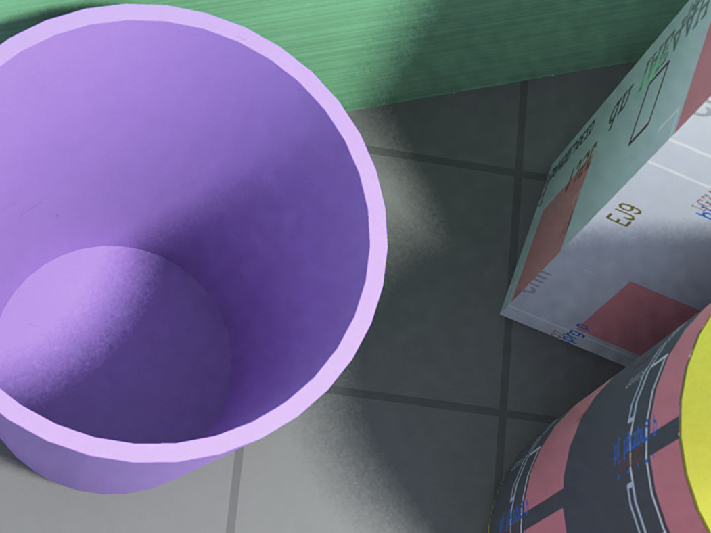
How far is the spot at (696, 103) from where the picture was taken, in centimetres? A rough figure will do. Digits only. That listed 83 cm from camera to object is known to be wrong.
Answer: 30
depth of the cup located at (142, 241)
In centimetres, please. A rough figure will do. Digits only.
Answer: 39
